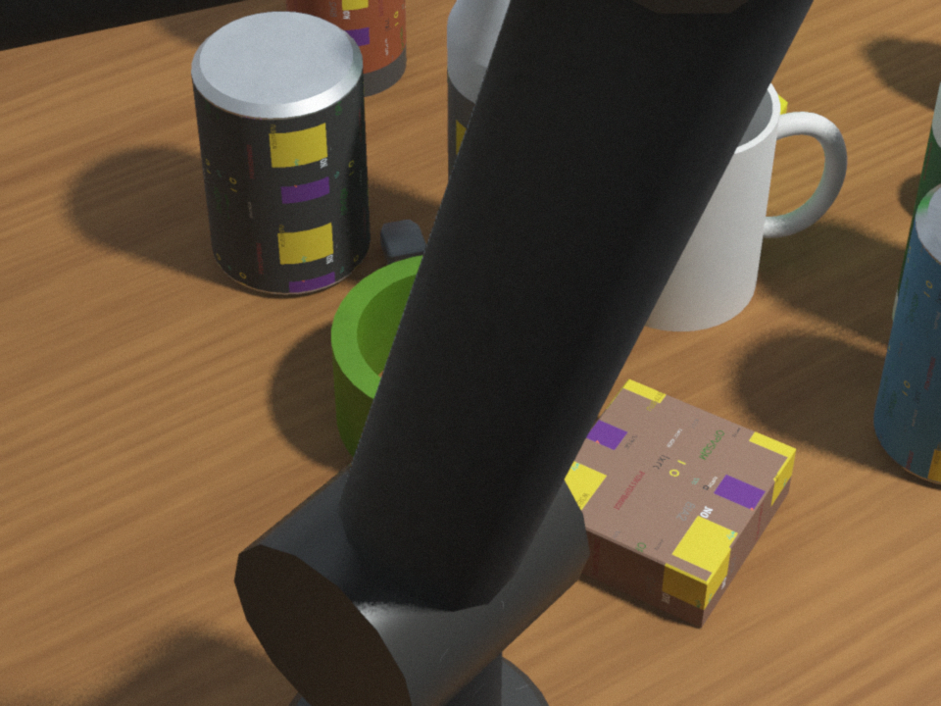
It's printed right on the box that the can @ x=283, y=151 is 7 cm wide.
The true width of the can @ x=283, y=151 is 7 cm.
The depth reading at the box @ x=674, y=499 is 78 cm.
